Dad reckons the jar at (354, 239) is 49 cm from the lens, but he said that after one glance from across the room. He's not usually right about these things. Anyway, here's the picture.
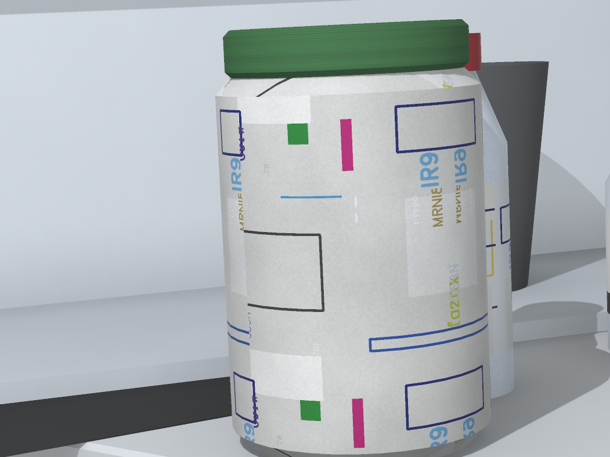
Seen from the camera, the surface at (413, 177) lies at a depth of 43.6 cm.
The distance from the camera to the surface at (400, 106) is 43.2 cm.
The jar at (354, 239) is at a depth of 43.5 cm.
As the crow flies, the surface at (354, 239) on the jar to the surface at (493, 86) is 24.4 cm.
